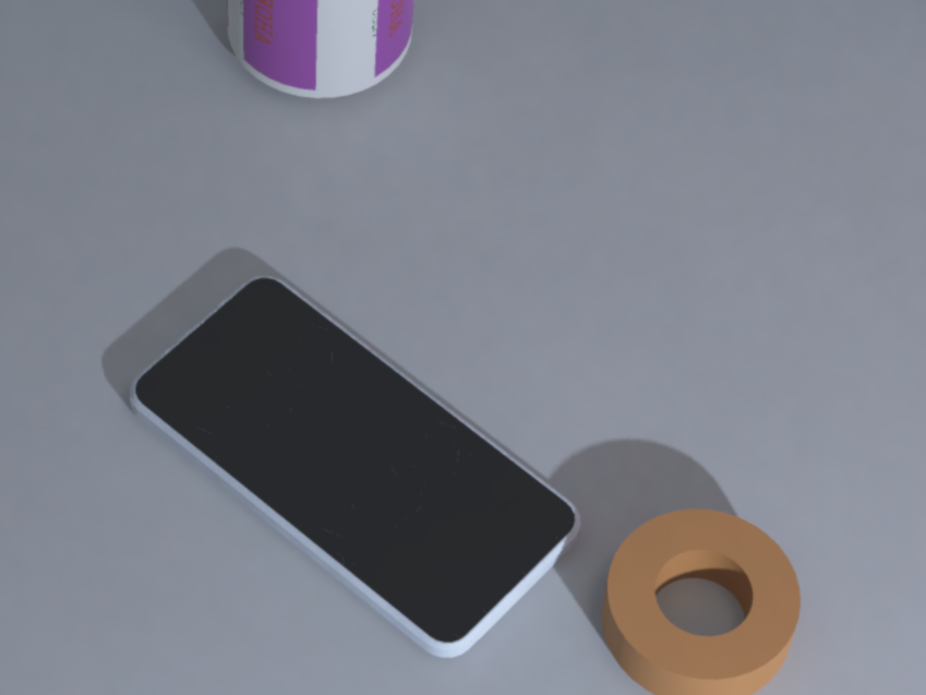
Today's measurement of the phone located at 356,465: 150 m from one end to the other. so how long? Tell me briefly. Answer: About 151 millimetres, going by the photo. Is 150 m a typo?
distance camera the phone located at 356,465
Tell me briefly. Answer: About 978 millimetres.
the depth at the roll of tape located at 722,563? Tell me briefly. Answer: It's 955 millimetres away.
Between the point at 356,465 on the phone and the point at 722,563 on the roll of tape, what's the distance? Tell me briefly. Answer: ~127 millimetres
